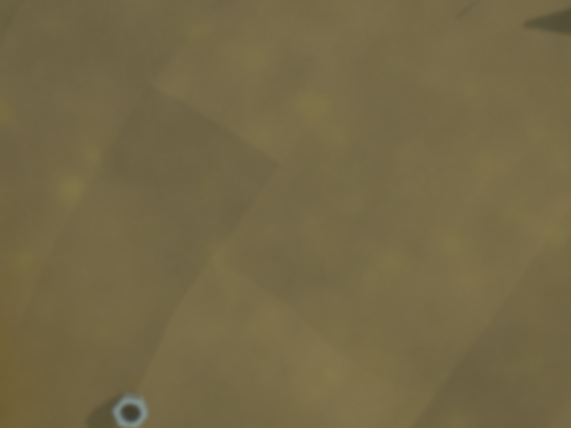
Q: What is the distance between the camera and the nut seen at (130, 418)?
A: 254 millimeters
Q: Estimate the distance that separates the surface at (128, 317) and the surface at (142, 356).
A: 13 millimeters
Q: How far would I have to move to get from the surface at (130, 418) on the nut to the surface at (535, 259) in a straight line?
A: 135 millimeters
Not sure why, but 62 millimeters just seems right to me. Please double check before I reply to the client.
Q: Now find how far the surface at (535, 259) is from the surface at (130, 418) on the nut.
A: 135 millimeters
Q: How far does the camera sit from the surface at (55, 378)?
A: 249 millimeters
